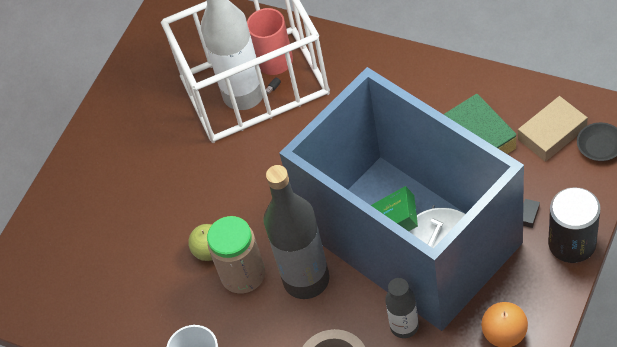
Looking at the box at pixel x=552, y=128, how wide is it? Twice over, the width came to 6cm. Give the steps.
Physical size = 6.0 cm (given)
There's nothing to calculate: the width is 6.0 cm.
